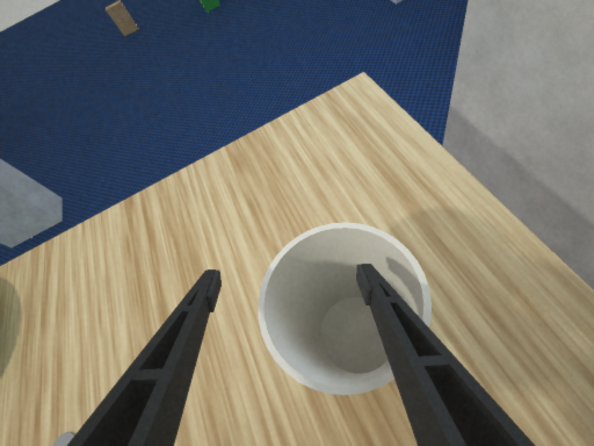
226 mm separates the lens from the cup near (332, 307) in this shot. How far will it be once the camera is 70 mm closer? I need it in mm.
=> 156 mm
